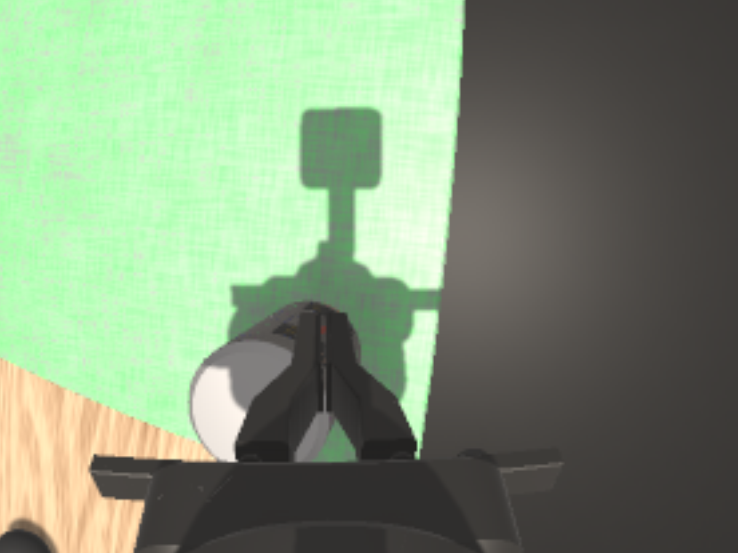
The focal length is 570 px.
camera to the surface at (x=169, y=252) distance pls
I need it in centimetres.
36.3 centimetres
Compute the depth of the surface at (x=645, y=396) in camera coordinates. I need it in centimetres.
123 centimetres
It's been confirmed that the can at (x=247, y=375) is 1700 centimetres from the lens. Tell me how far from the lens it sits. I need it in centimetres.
It looks closer to 23.7 centimetres, so I'd double-check that 1700 centimetres.
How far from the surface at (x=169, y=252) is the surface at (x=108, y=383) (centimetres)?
11.2 centimetres
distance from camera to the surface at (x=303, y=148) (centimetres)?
34.6 centimetres
